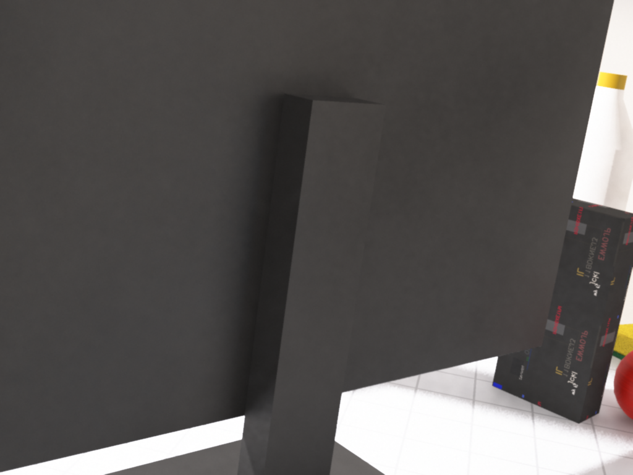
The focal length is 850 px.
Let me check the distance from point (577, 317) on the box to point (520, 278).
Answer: 13.2 centimeters
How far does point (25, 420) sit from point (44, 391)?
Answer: 1.7 centimeters
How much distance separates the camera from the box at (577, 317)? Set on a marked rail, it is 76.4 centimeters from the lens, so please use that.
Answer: 76.4 centimeters
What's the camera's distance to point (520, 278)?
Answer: 66.5 centimeters
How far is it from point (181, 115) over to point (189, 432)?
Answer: 31.3 centimeters
